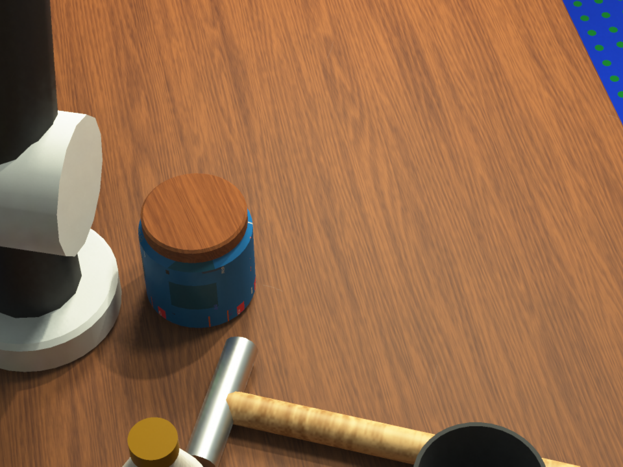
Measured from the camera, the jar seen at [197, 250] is 1.1 meters away.
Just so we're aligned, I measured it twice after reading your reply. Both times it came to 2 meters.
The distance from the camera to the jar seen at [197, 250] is 2 meters.
